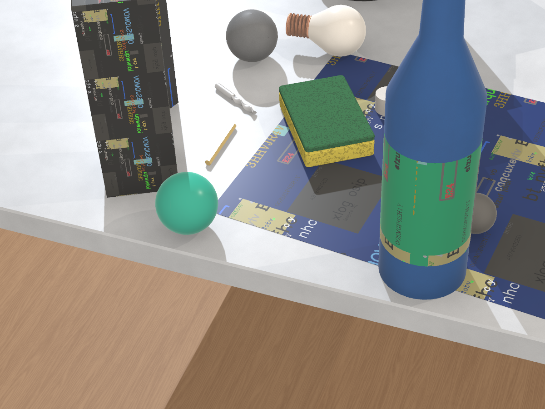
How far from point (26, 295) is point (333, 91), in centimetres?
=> 116.6 centimetres
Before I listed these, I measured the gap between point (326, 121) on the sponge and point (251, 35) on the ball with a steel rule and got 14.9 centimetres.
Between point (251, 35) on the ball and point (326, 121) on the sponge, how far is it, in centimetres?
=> 14.9 centimetres
